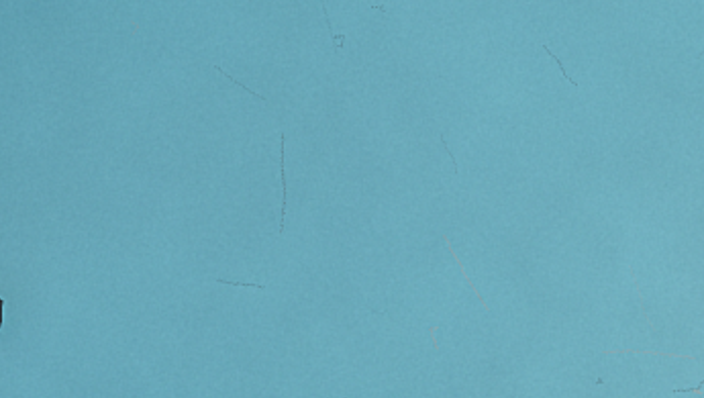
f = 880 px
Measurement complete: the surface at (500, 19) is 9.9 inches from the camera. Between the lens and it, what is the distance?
9.9 inches
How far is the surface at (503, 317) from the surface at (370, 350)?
1.4 inches
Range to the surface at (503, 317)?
8.9 inches
